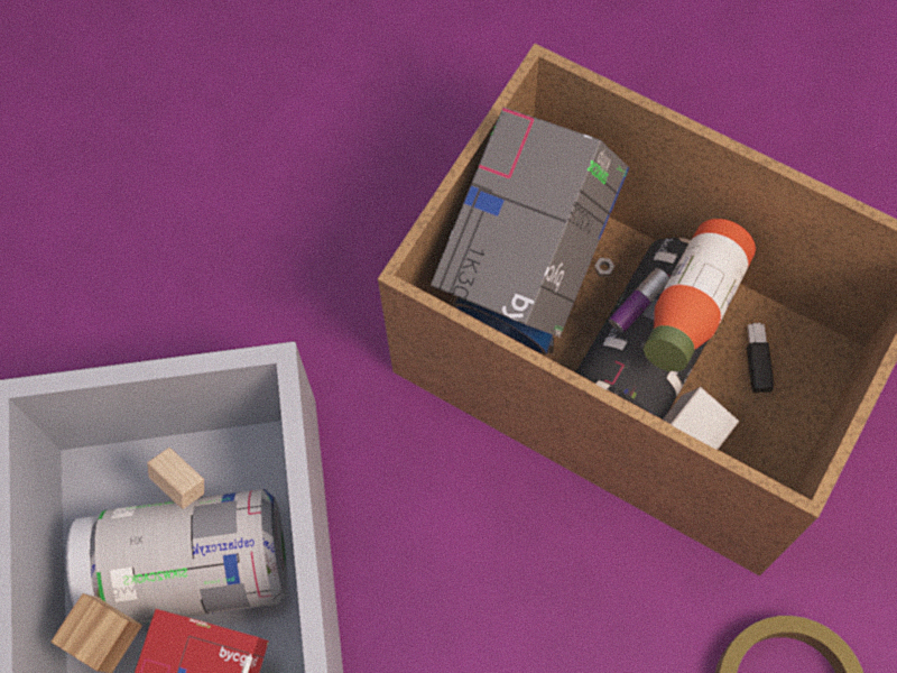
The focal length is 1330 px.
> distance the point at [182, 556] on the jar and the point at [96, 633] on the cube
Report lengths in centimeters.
7.2
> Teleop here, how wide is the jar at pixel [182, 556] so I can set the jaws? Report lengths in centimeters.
7.5
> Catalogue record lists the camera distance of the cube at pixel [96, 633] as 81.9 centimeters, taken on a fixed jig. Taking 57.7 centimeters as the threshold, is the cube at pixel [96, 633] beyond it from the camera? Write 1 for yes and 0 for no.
1
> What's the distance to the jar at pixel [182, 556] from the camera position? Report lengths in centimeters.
85.8
